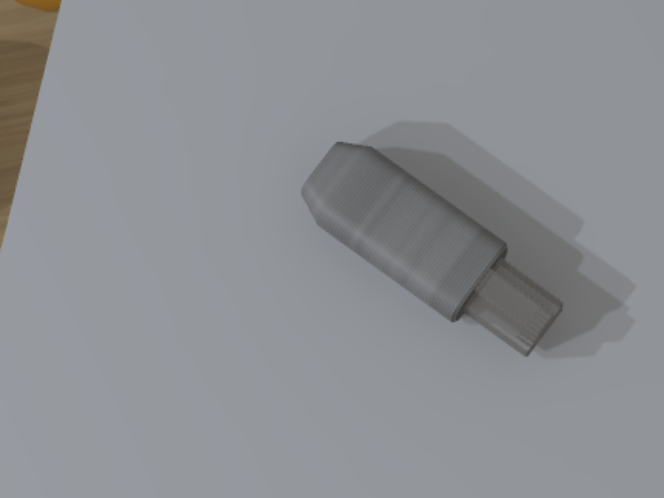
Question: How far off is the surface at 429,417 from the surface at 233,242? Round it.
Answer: 2 in

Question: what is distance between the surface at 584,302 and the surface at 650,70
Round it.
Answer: 2 in

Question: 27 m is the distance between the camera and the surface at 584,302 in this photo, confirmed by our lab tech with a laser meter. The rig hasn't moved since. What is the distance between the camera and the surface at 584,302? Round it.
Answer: That 27 m doesn't fit this picture. I'd estimate 27 in.

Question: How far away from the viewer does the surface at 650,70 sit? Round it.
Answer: 28 in

